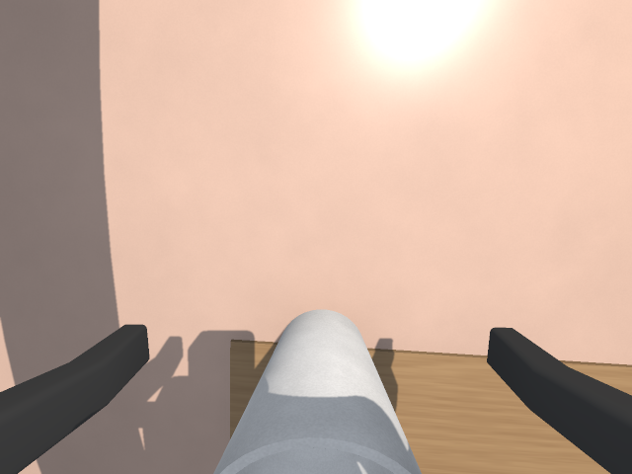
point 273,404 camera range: 4.1 inches.
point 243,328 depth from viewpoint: 7.7 inches.
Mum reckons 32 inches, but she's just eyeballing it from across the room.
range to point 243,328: 7.7 inches.
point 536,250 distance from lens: 7.1 inches.
